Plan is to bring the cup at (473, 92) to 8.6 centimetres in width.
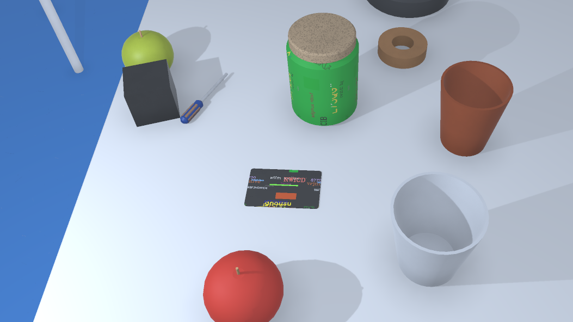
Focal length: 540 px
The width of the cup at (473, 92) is 7.3 centimetres.
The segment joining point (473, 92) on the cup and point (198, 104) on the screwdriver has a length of 35.5 centimetres.
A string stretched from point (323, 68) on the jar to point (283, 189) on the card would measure 14.9 centimetres.
